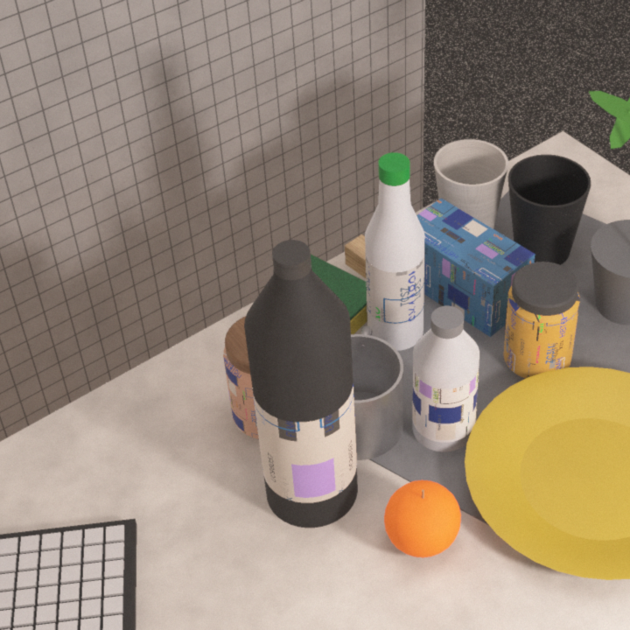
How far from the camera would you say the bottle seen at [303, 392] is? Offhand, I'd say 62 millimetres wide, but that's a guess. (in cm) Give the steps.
Physical size ~ 8.4 cm
Edges: (252, 388), (351, 379)
Size in pixels = sqrt((351 - 252)**2 + (388 - 379)**2) = 99 px
Focal length ~ 1260 px
Distance = focal length * physical size / size in pixels = 1260 * 8.4 / 99 = 106.9 cm
